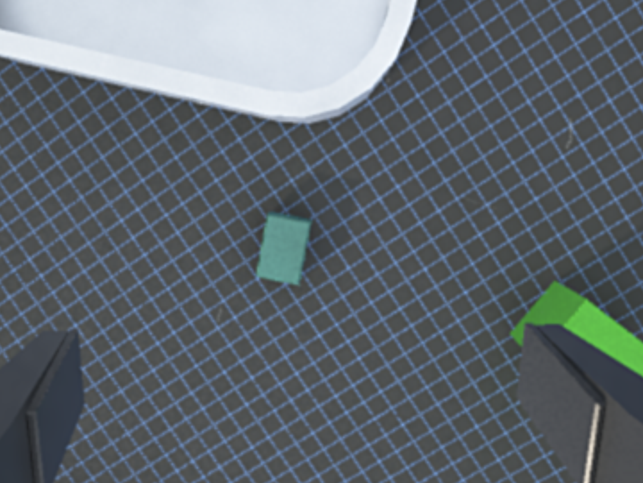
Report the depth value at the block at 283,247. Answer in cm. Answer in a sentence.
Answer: The block at 283,247 sits 32.4 cm from the camera.
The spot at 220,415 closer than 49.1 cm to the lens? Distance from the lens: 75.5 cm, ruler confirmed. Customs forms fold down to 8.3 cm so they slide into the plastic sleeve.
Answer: no
